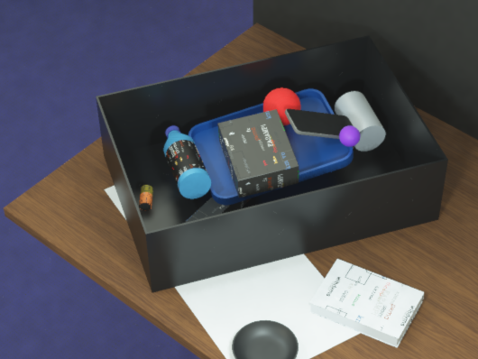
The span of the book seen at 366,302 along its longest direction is 0.6 ft.
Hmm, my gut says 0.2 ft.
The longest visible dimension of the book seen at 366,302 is 0.6 ft.
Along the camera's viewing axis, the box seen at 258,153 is 7.7 ft out.
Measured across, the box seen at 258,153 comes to 0.4 ft.
